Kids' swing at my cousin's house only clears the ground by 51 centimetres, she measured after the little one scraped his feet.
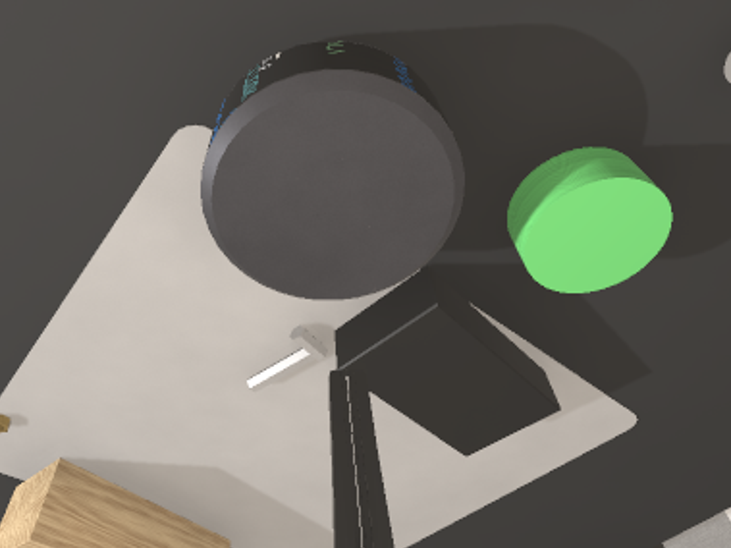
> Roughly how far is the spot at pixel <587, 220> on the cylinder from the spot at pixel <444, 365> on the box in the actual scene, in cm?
Roughly 8 centimetres.
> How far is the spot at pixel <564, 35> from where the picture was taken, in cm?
It's about 19 centimetres away.
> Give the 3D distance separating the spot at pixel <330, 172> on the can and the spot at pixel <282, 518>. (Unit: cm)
They're about 28 centimetres apart.
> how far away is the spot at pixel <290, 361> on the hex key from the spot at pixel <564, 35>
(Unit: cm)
17 centimetres
